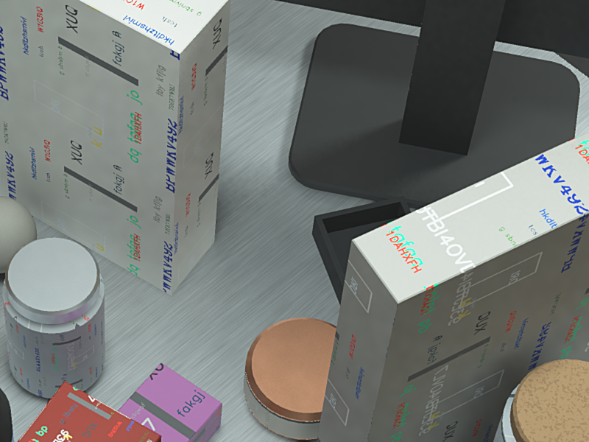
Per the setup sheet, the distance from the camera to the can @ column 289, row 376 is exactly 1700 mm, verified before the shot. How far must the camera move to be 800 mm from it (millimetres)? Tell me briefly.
That comes to 900 mm.
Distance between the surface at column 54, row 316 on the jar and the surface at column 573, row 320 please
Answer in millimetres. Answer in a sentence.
The straight-line distance between the surface at column 54, row 316 on the jar and the surface at column 573, row 320 is 446 mm.
